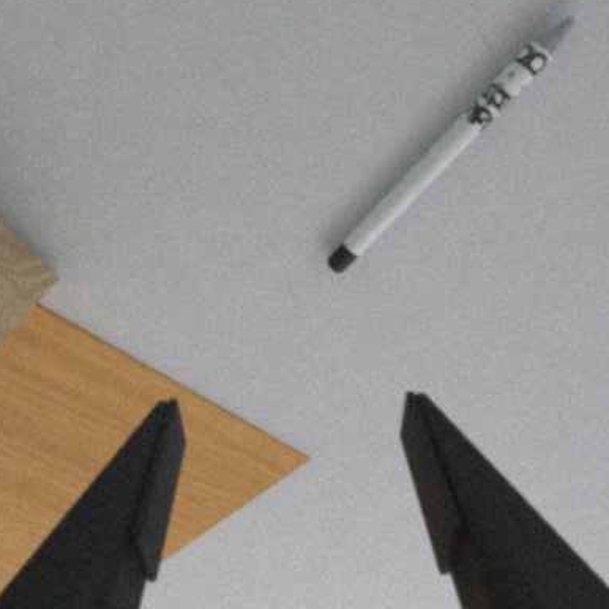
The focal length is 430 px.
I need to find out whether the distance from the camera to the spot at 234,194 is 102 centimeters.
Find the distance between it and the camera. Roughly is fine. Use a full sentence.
The spot at 234,194 sits 14 centimeters from the camera.
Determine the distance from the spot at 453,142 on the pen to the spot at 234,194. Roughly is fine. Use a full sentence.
The 3D distance between the spot at 453,142 on the pen and the spot at 234,194 comes to 7 centimeters.
